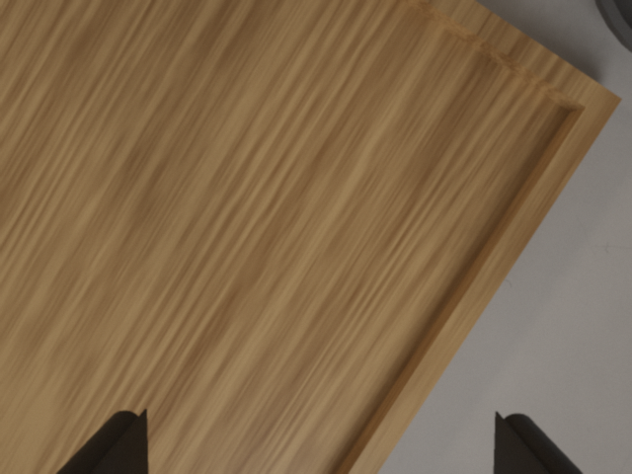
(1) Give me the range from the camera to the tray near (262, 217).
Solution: 6 in
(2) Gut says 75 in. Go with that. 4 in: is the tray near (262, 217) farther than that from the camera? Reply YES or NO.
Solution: YES
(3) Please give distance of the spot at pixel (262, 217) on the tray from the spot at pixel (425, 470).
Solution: 4 in
